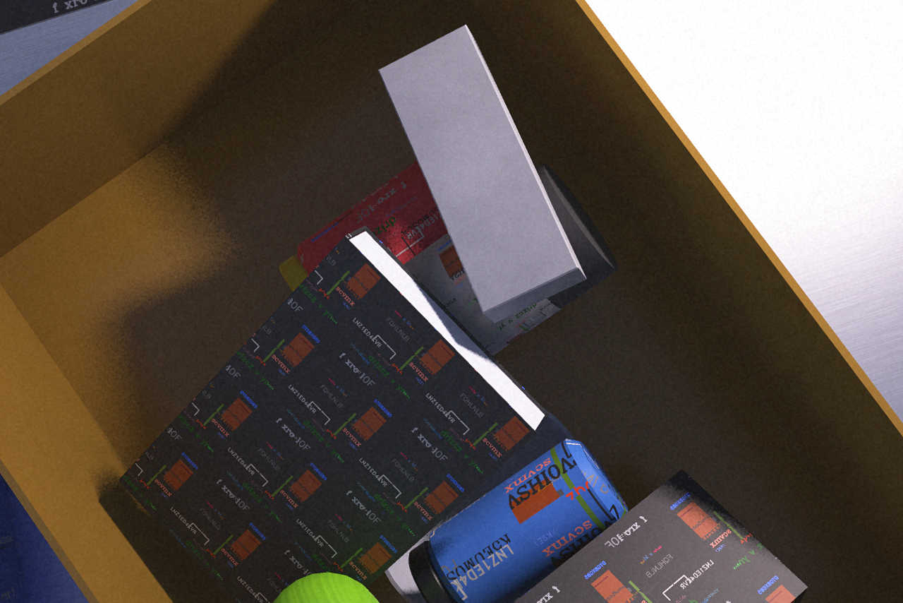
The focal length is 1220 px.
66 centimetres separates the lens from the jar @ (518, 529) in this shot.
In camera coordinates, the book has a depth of 63 centimetres.
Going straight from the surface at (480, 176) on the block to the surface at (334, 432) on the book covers 15 centimetres.
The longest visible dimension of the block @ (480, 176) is 15 centimetres.
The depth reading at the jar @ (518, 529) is 66 centimetres.
